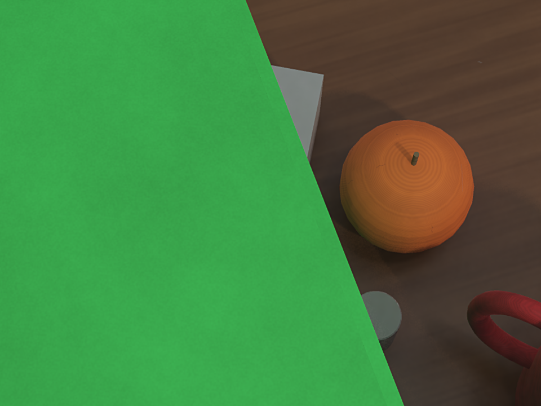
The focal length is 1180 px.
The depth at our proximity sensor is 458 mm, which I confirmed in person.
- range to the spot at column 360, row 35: 612 mm.
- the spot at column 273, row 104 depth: 325 mm.
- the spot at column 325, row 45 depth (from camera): 610 mm.
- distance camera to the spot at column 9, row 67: 328 mm.
